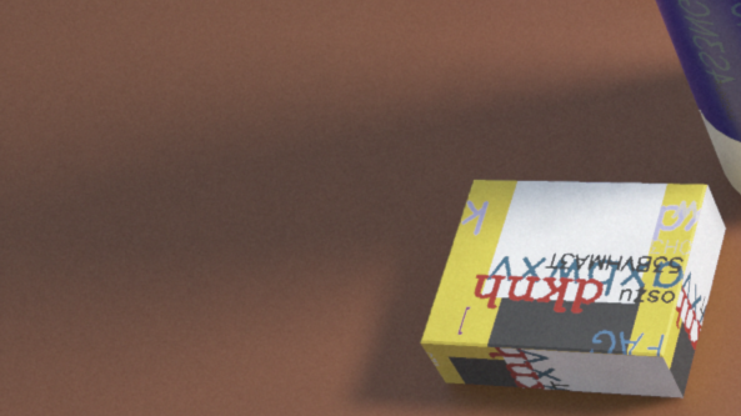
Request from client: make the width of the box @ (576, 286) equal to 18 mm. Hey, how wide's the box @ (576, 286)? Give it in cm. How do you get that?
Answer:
Depth ≈ 75.2 cm
Edge pixels: (443, 275), (709, 292)
Span in pixels = √((709 − 443)² + (292 − 275)²) = 267 px
Focal length ≈ 2110 px
Actual span = depth × span in pixels ÷ focal length = 75.2 × 267 ÷ 2110 = 9.5 cm
